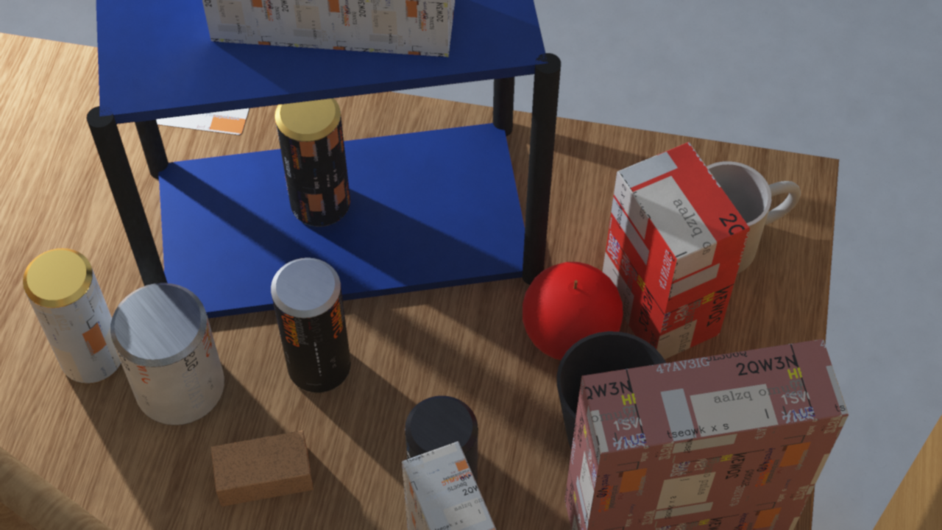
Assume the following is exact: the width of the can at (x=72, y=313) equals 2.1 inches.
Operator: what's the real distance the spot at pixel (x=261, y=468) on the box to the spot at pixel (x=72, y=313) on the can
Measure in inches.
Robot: 7.6 inches.
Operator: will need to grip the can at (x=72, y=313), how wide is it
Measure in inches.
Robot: 2.1 inches.
